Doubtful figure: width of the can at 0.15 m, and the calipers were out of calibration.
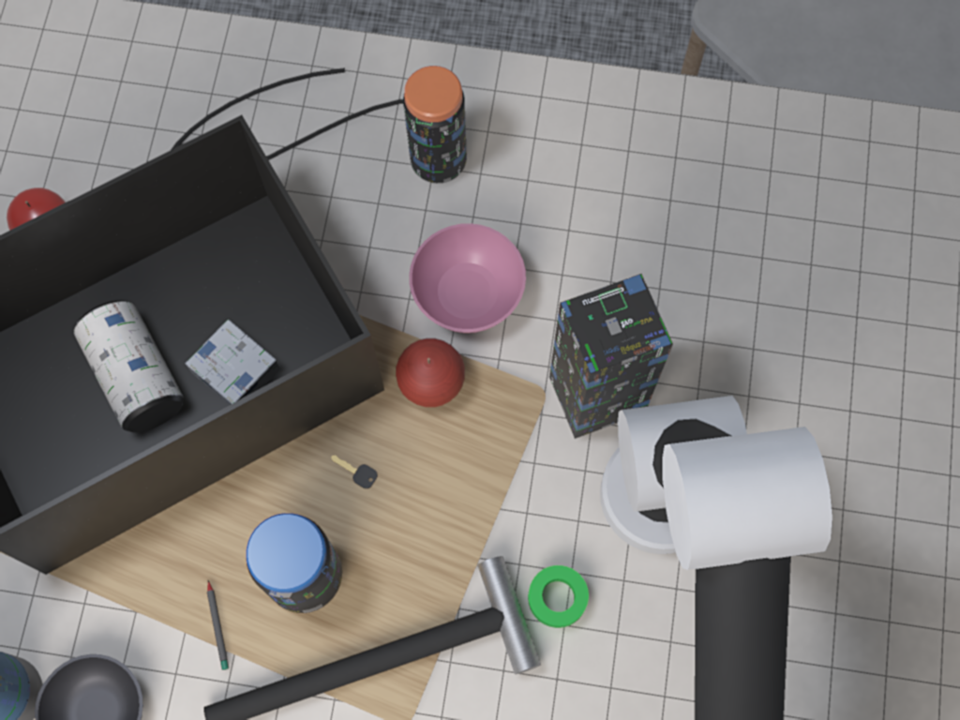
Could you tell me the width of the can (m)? 0.06 m
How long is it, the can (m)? 0.13 m
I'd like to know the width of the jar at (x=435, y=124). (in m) 0.06 m
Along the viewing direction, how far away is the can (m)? 1.3 m
